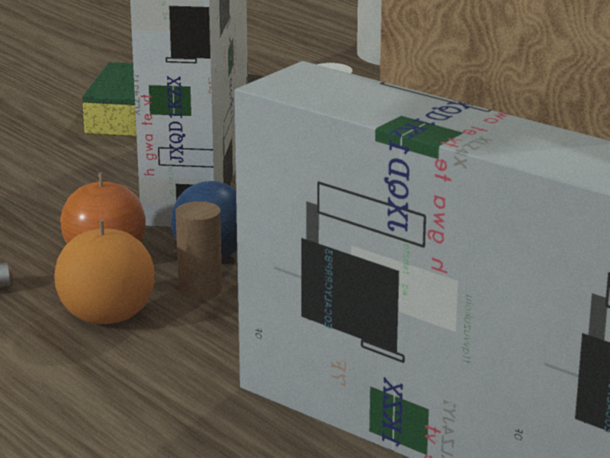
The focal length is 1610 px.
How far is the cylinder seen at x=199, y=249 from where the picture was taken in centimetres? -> Approx. 108.5 cm
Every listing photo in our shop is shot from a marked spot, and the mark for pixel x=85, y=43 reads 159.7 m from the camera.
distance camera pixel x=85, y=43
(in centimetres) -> About 159.7 cm, going by the photo. Is 159.7 m a typo?
